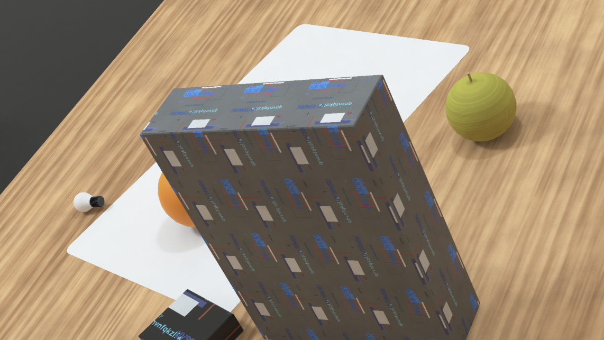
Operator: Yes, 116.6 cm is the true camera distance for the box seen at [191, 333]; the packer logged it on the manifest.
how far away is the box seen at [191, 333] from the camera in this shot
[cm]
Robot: That's given as 116.6 cm.
